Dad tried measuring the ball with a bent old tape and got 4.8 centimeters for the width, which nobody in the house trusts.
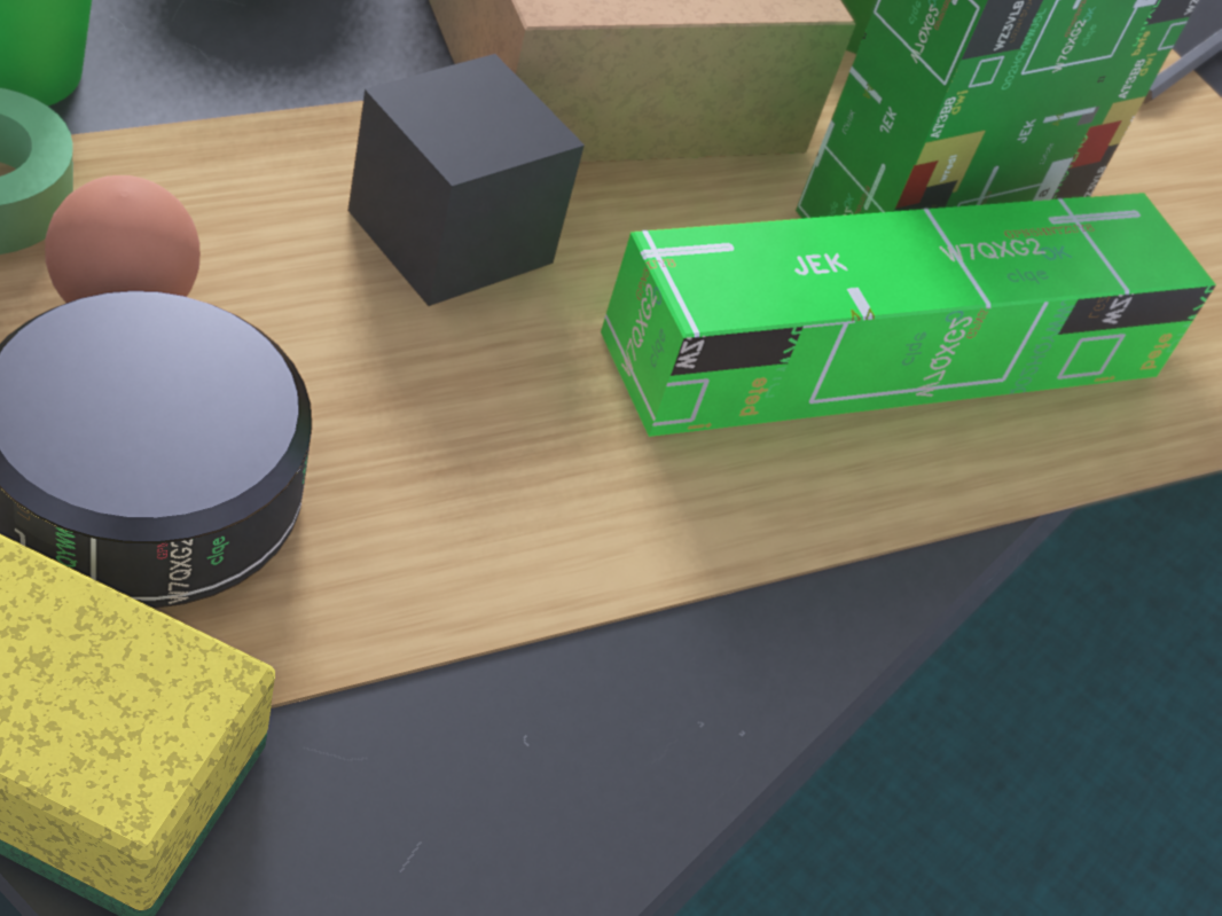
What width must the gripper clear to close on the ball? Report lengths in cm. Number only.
4
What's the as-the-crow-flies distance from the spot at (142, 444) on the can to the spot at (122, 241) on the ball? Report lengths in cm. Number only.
7
